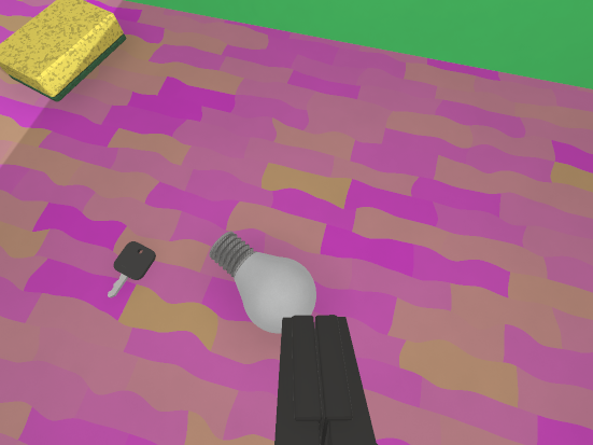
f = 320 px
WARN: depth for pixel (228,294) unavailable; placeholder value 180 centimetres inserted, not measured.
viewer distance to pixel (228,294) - 25 centimetres
